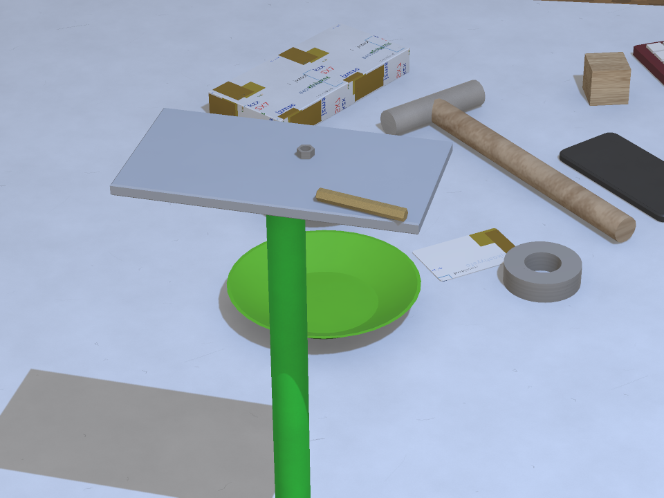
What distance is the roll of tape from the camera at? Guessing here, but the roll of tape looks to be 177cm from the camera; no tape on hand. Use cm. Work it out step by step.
Actual span ≈ 6.5 cm
Edges: (504, 270), (581, 273)
Span in the image = √((581 − 504)² + (273 − 270)²) = 77 px
Focal length ≈ 1880 px
Distance = focal length × actual span ÷ span in the image = 1880 × 6.5 ÷ 77 = 158.7 cm
